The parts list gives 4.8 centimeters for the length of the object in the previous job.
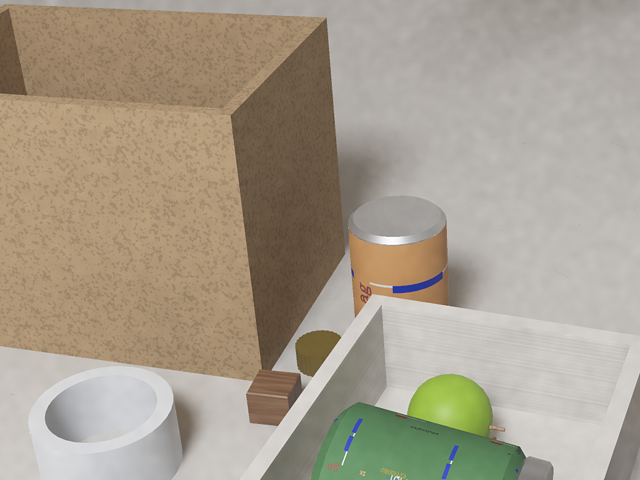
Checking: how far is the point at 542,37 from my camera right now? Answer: 153.5 centimeters.
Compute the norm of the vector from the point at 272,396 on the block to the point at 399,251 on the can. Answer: 13.8 centimeters.
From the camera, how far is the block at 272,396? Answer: 86.7 centimeters.
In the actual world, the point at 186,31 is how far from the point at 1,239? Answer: 23.2 centimeters.
